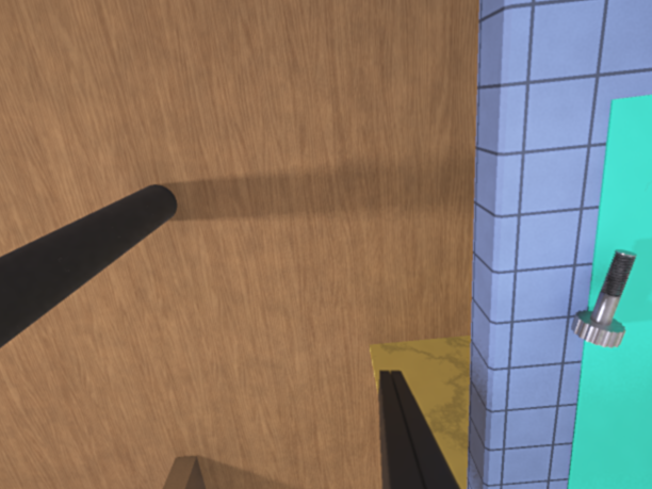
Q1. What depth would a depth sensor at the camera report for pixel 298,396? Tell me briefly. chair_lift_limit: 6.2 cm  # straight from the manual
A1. The range from the camera to pixel 298,396 is 112.3 cm.

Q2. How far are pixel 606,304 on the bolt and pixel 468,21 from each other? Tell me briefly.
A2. Measured point to point, pixel 606,304 on the bolt and pixel 468,21 are 81.3 cm apart.

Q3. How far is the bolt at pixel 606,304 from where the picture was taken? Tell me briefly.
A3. In camera coordinates, the bolt at pixel 606,304 has a depth of 16.8 cm.

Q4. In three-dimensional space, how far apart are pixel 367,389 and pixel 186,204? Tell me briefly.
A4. A straight line from pixel 367,389 to pixel 186,204 would be 70.2 cm long.

